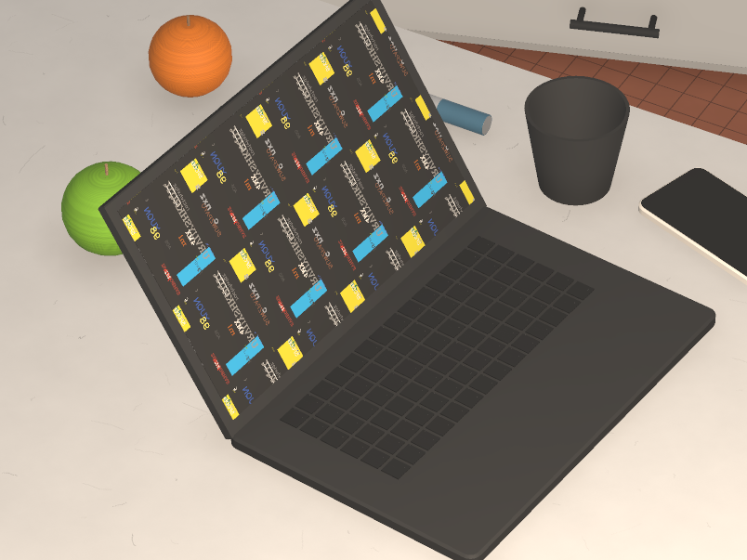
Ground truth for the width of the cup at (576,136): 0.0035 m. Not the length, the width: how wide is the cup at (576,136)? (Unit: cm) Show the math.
0.0035 m can't be right, so I'll go by the picture.
Depth ≈ 296.1 cm
Edges: (530, 140), (622, 140)
Apparent span = 622 - 530 = 92 px
Focal length ≈ 3690 px
True span = depth × apparent span / focal length = 296.1 × 92 / 3690 = 7.4 cm
